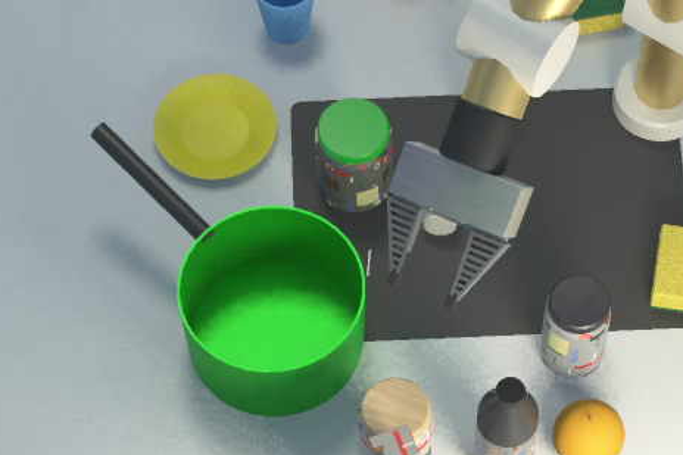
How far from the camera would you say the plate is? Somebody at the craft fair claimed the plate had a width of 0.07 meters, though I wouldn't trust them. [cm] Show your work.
Real size ≈ 14.0 cm
Opposite edges: (153, 126), (275, 126)
Apparent size = 275 - 153 = 122 px
Focal length ≈ 2320 px
Distance = focal length * real size / apparent size = 2320 * 14.0 / 122 = 266.2 cm
